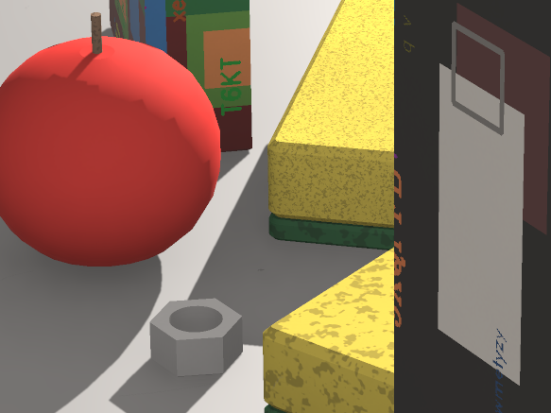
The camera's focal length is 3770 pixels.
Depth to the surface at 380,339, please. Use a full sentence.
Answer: The surface at 380,339 is at a depth of 86 centimeters.
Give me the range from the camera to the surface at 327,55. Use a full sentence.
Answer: The surface at 327,55 sits 99.4 centimeters from the camera.
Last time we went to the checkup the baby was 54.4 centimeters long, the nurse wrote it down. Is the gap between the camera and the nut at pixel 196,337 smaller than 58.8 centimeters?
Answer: No.
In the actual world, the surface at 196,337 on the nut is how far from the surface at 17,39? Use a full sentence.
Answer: The straight-line distance between the surface at 196,337 on the nut and the surface at 17,39 is 19.9 centimeters.
